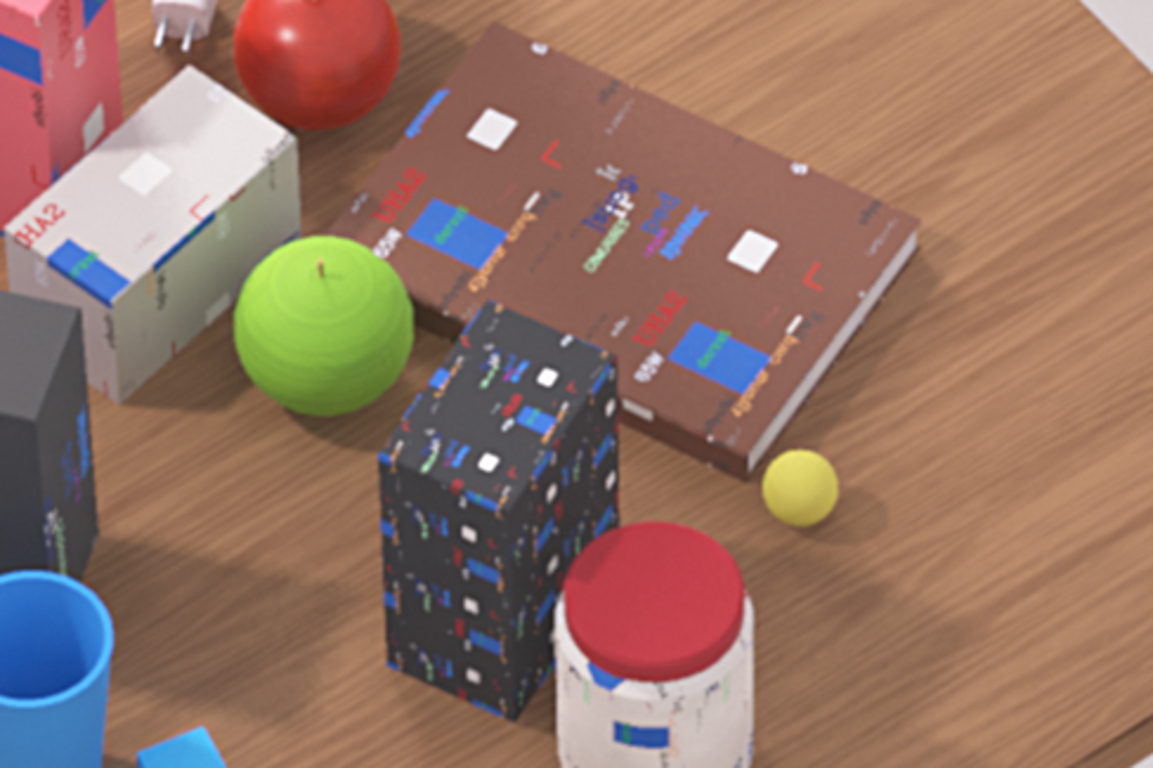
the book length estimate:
0.2 meters.
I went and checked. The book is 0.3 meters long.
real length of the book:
0.3 meters.
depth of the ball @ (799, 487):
6 meters.
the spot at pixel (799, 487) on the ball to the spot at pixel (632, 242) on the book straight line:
0.2 meters.
